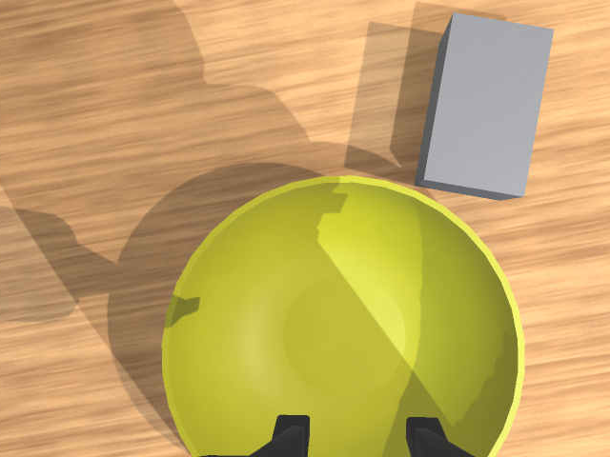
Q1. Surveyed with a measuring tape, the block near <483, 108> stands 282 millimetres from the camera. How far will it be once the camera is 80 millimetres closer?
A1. Going by the figure you gave, it's 202 millimetres.

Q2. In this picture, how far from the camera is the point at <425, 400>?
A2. It's 323 millimetres away.

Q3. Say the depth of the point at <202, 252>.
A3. 288 millimetres from the camera.

